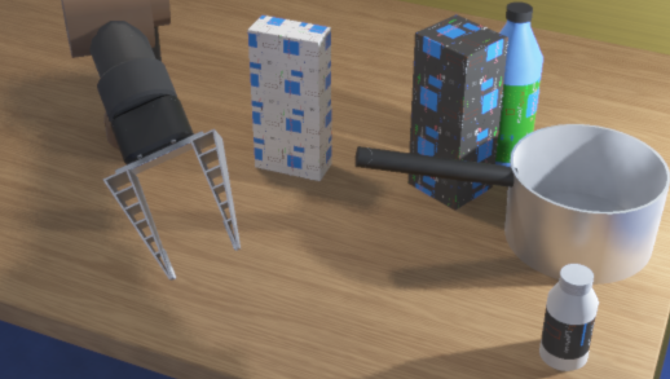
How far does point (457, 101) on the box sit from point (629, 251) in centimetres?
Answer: about 24.1cm
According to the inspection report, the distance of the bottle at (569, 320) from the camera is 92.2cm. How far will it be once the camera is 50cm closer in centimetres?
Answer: 42.2cm
